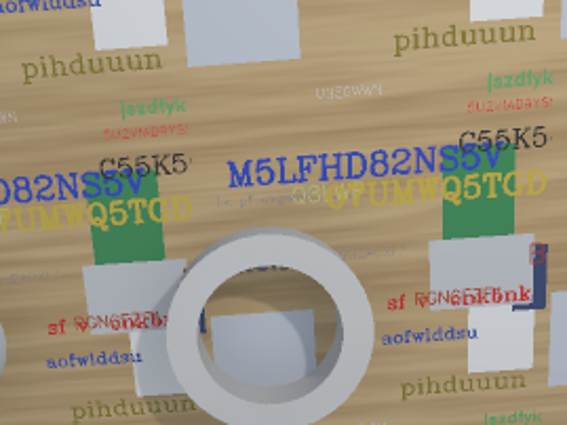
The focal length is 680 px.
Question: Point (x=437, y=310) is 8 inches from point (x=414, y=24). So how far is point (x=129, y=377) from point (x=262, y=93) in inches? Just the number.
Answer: 9.1

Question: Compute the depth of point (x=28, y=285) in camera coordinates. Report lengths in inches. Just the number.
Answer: 19.2

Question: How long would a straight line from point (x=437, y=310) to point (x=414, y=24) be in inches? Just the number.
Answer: 8

